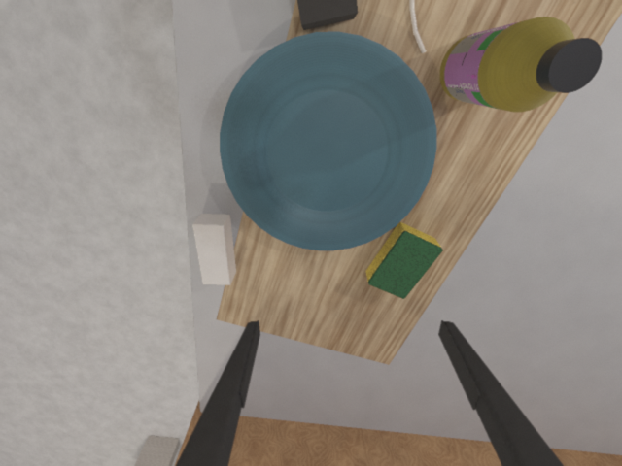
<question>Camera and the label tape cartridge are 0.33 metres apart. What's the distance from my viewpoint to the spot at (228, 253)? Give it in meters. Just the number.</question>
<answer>0.408</answer>
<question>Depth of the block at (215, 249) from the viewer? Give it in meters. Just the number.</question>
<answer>0.394</answer>
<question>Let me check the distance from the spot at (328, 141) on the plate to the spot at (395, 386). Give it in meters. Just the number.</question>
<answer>0.453</answer>
